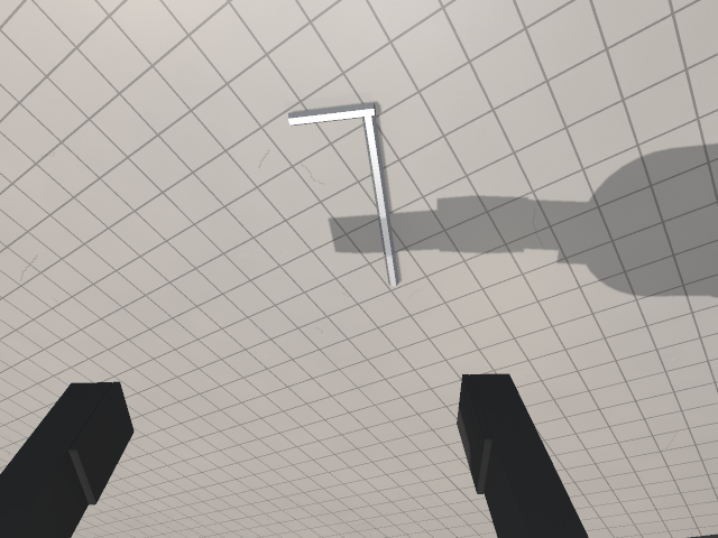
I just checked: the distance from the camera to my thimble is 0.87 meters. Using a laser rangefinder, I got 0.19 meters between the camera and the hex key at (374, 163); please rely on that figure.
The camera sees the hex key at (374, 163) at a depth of 0.19 meters.
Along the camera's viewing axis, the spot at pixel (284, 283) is 0.24 meters out.
